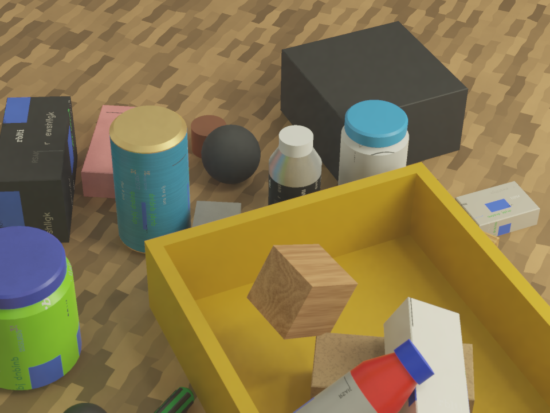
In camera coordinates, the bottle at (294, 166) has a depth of 104.7 centimetres.
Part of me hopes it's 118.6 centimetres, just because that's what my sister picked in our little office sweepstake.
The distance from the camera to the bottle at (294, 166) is 104.7 centimetres.
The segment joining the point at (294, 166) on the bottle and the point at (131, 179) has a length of 14.3 centimetres.
